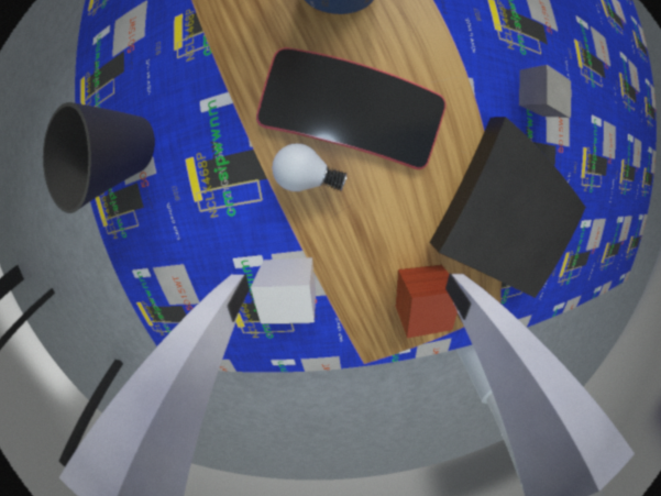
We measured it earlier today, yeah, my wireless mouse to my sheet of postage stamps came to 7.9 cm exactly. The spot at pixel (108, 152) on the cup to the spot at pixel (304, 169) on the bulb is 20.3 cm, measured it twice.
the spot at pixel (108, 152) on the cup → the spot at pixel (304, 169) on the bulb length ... 20.3 cm.
